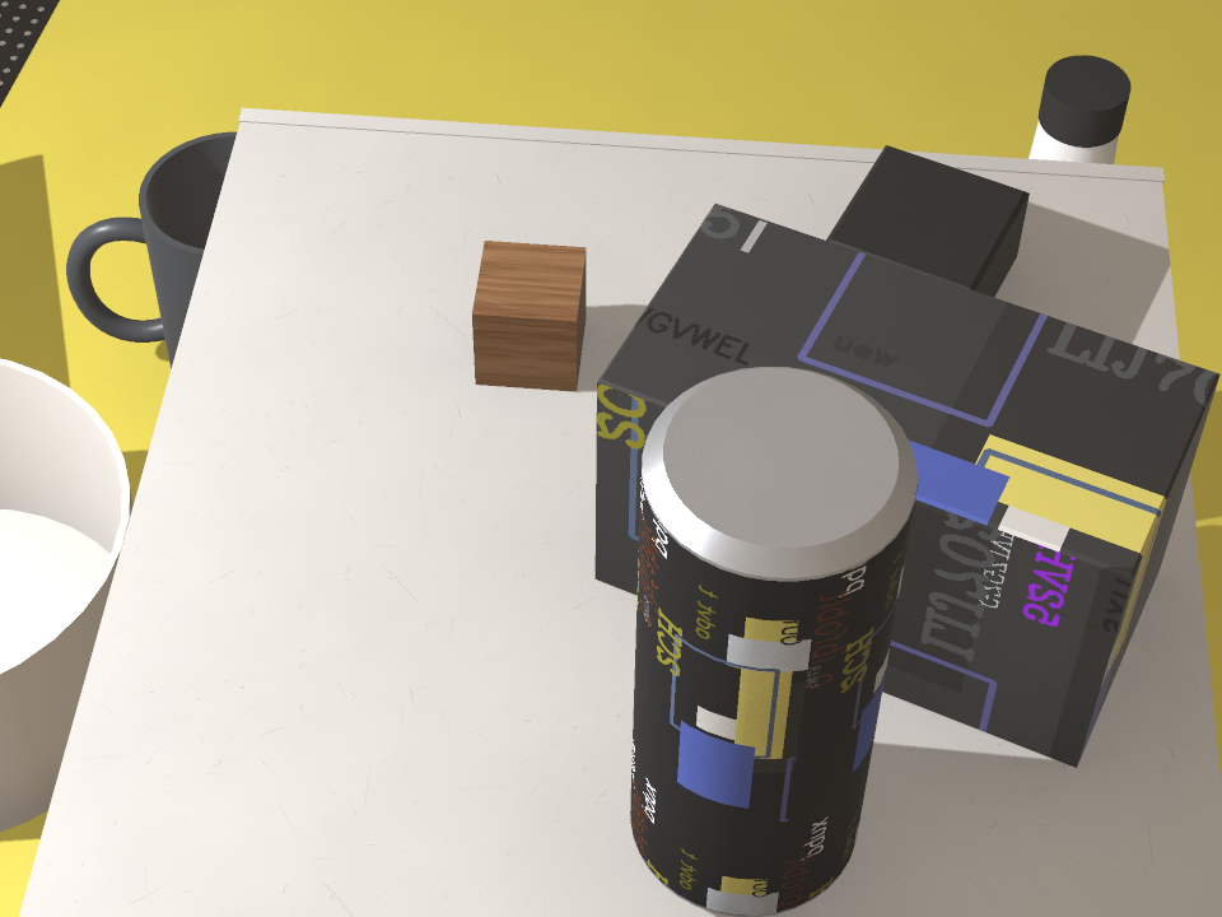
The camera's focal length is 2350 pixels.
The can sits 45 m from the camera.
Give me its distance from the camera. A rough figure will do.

That 45 m doesn't fit this picture. I'd estimate 45 cm.

